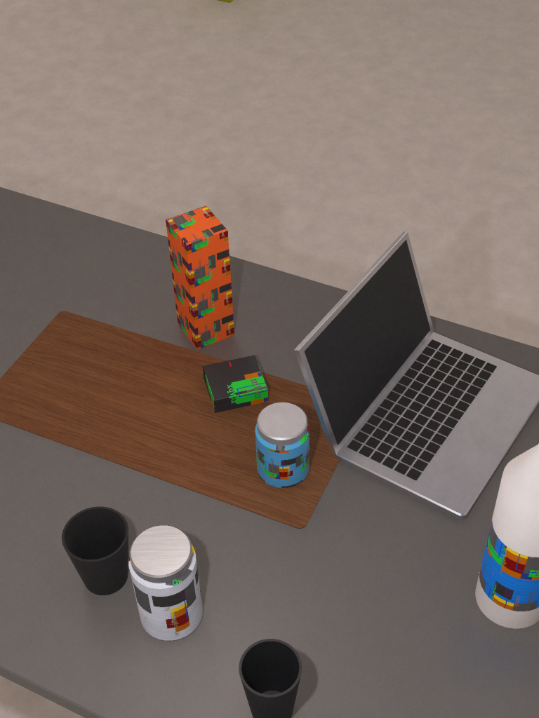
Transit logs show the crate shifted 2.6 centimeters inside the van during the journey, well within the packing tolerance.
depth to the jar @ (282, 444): 129.7 centimeters
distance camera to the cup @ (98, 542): 126.8 centimeters
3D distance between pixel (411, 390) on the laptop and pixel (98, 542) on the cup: 51.6 centimeters
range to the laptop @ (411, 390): 147.3 centimeters
